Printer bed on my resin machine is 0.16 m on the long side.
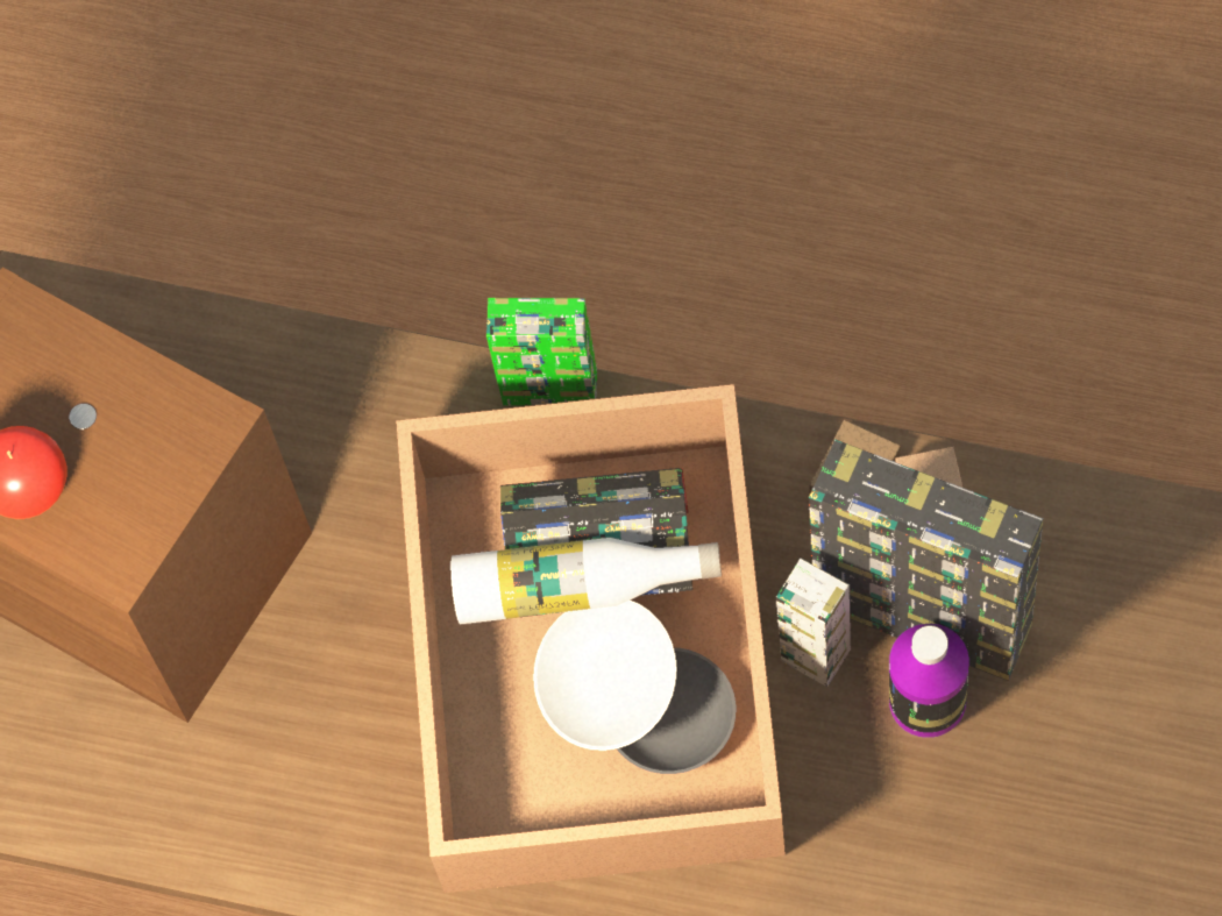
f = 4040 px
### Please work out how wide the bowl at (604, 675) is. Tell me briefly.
0.13 m

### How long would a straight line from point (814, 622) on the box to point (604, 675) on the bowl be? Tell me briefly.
About 0.22 m apart.

